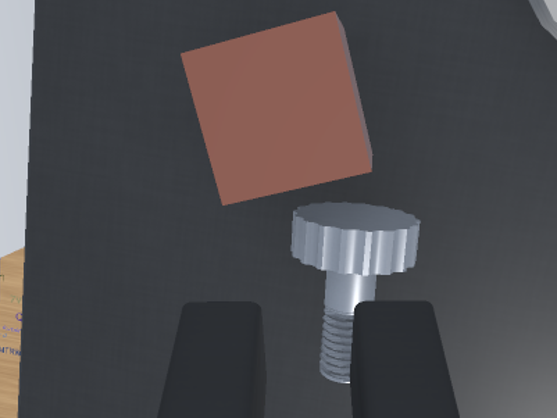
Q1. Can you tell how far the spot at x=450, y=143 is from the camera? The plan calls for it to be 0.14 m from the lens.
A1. 0.182 m.

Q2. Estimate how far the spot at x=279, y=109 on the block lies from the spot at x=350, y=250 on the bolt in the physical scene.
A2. 0.043 m.

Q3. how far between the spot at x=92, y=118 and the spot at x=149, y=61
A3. 0.029 m.

